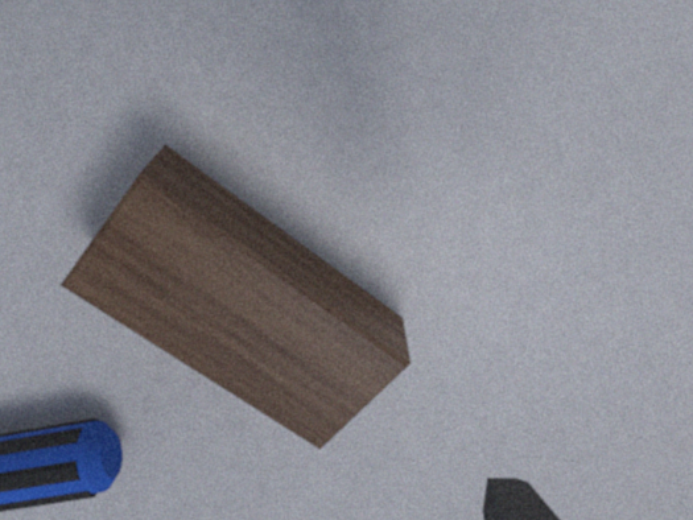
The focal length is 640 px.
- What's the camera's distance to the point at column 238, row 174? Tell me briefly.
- Maybe 14.6 centimeters.
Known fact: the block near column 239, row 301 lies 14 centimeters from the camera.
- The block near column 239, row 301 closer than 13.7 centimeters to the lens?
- No
